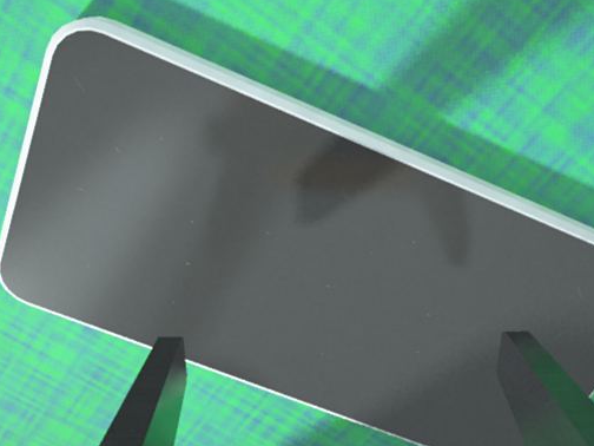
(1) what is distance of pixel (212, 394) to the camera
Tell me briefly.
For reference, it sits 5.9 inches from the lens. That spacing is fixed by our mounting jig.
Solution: The camera is 5.9 inches from pixel (212, 394).
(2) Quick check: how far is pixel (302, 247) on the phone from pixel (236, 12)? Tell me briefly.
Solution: 1.9 inches
